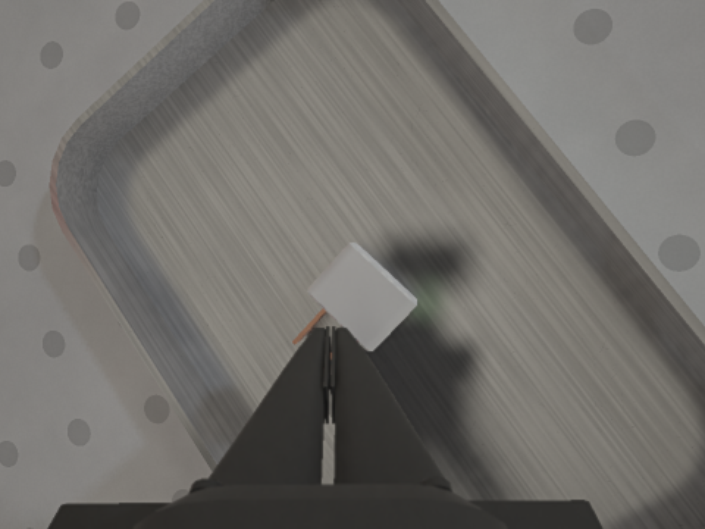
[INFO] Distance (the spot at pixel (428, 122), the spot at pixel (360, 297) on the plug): 3 in
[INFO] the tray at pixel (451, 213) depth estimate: 6 in
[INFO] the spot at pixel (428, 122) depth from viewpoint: 6 in
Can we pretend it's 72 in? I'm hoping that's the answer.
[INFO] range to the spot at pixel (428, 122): 6 in
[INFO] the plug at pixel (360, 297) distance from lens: 5 in
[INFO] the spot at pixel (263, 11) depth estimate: 6 in
